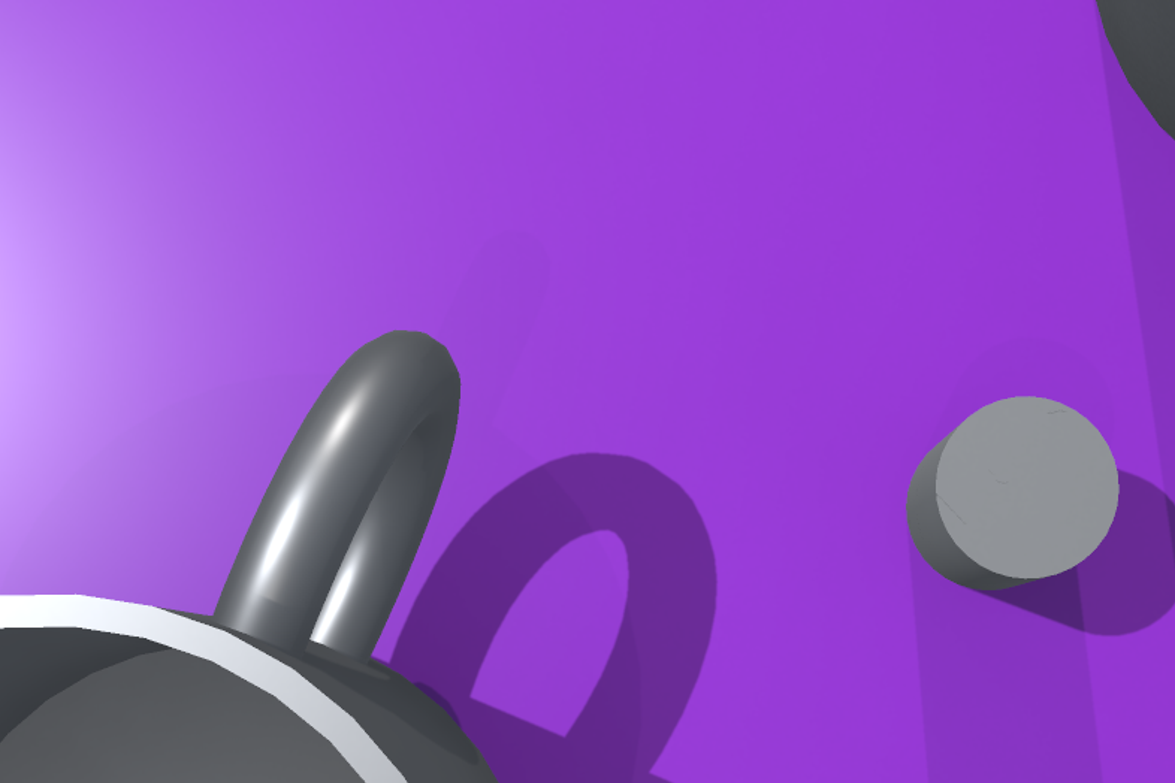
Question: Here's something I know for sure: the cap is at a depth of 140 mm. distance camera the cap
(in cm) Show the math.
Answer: Depth = 14.0 cm (given)
There's nothing to calculate: the depth is 14.0 cm.
